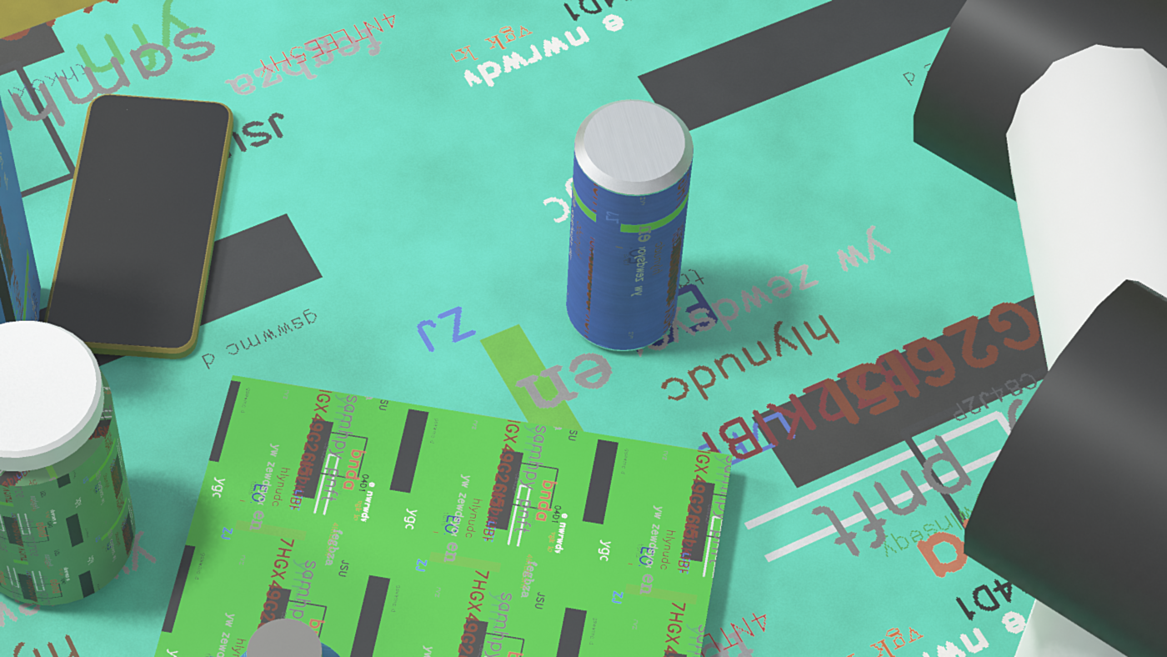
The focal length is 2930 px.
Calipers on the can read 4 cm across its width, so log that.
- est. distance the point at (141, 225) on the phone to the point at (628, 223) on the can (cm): 20
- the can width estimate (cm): 4
